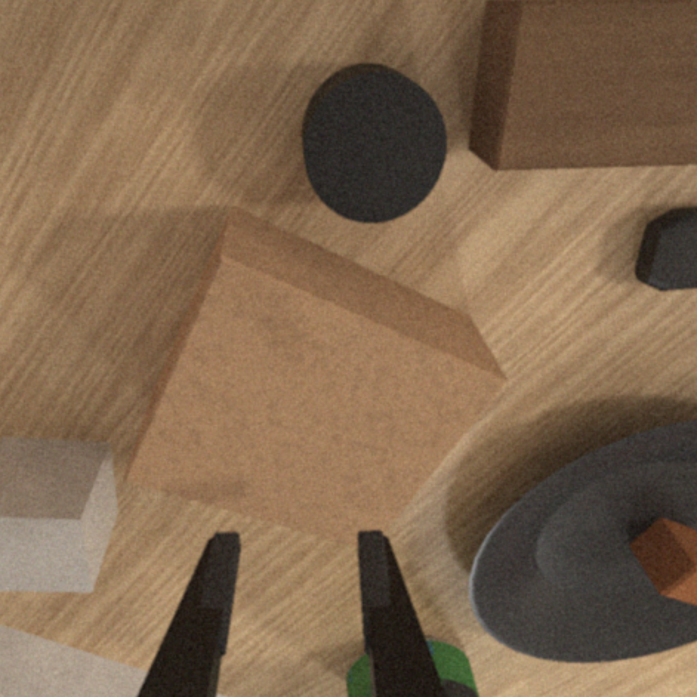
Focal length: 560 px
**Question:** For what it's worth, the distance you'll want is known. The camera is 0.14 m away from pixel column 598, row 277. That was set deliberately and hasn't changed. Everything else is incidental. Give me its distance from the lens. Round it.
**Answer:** Pixel column 598, row 277 is at a depth of 0.14 m.

